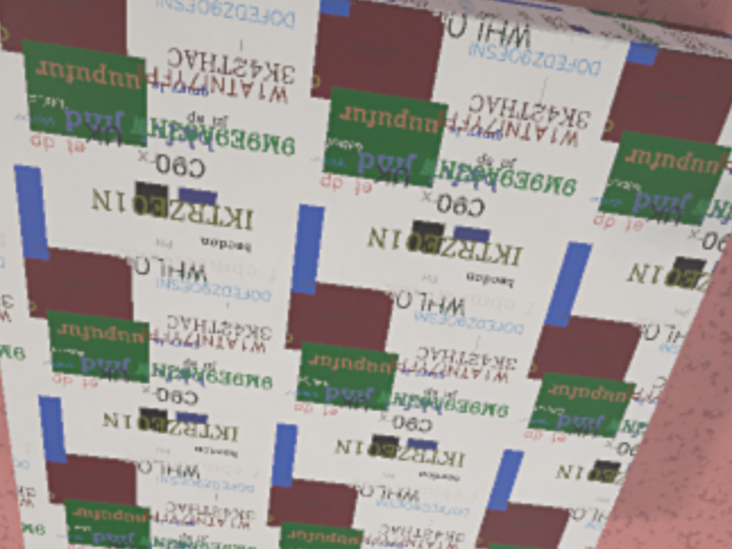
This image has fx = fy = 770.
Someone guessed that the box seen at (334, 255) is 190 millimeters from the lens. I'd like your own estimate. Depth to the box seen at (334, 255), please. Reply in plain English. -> Measured from the camera, the box seen at (334, 255) is 234 millimeters away.
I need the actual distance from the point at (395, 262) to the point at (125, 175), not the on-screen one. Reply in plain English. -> From the point at (395, 262) to the point at (125, 175) it is 81 millimeters.
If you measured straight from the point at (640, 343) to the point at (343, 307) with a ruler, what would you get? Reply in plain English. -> Taking depth into account, the point at (640, 343) and the point at (343, 307) are 96 millimeters apart.
